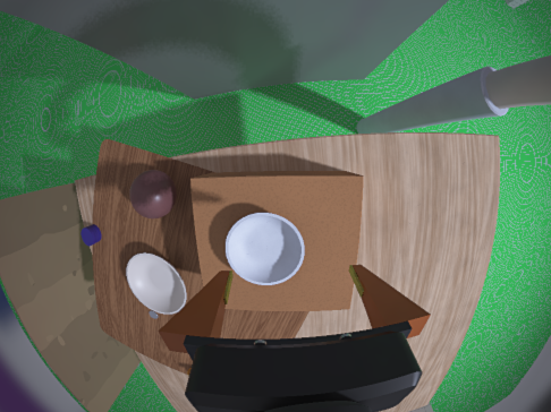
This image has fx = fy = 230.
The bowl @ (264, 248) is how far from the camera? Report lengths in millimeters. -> ~240 mm
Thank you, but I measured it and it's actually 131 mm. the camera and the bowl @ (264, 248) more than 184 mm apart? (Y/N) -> N
